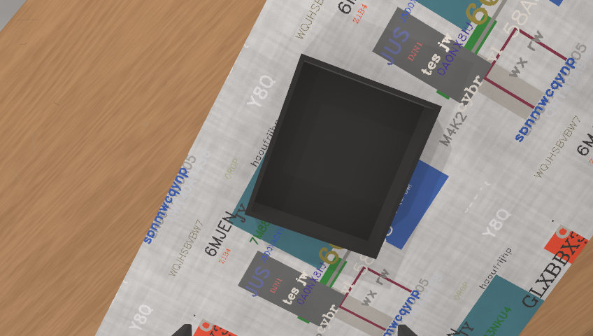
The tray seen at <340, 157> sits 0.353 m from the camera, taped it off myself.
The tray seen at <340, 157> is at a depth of 0.353 m.
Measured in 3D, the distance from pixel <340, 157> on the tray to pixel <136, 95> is 0.169 m.
